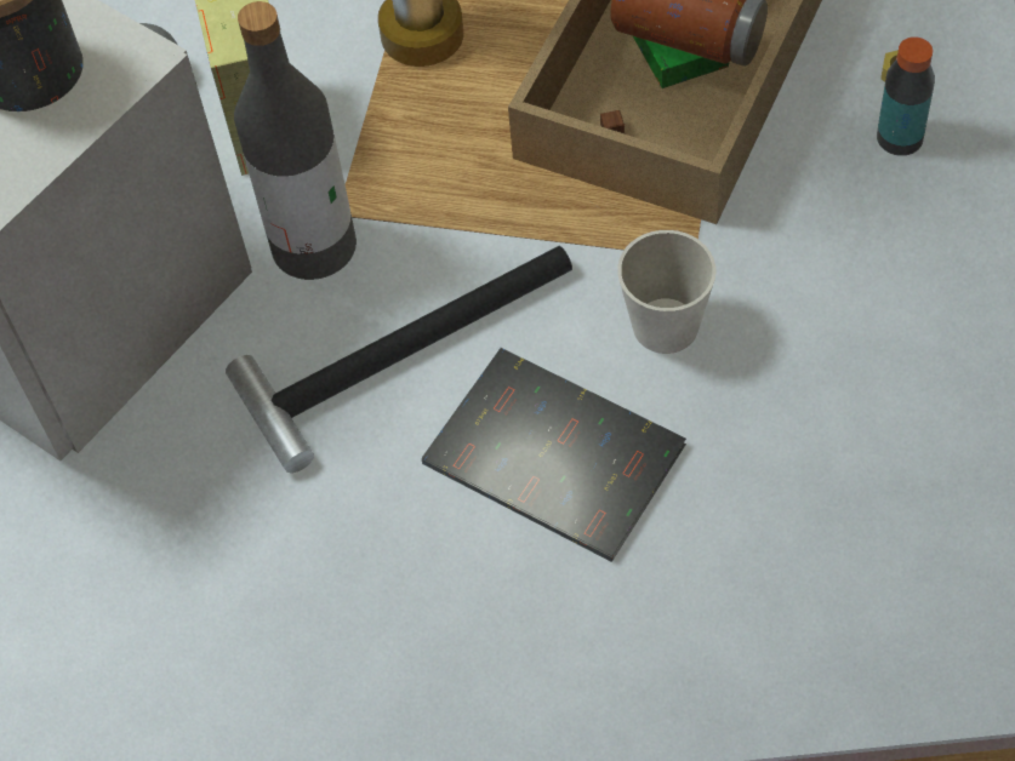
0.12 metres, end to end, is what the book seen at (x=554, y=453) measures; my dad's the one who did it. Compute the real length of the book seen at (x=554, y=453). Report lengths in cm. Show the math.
Actual size ≈ 12.0 cm (as stated)
There's nothing to calculate: the length is 12.0 cm.
